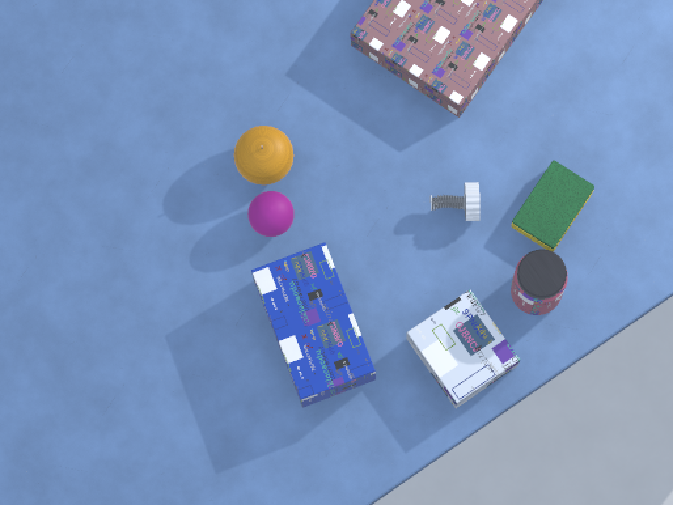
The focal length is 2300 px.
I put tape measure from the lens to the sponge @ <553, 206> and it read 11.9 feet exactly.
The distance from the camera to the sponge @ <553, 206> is 11.9 feet.
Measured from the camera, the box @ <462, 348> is 11.7 feet away.
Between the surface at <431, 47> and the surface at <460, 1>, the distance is 0.3 feet.
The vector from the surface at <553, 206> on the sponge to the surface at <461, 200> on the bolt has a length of 0.5 feet.
